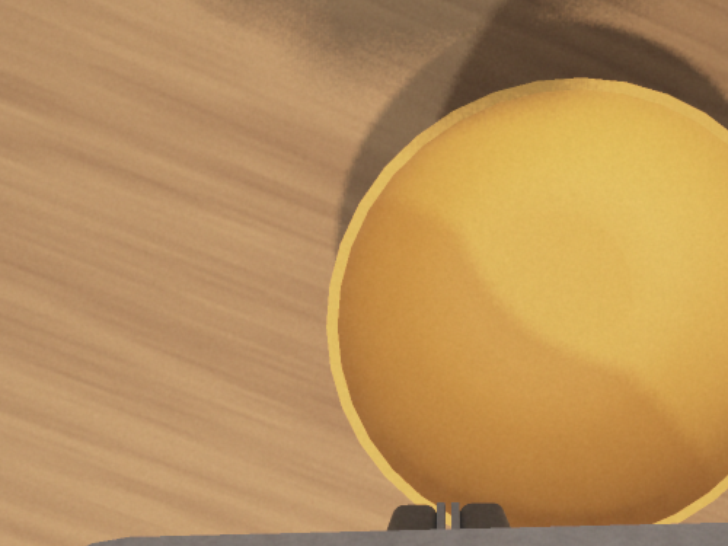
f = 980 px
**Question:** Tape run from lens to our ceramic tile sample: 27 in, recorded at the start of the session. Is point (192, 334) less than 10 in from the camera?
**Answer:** no

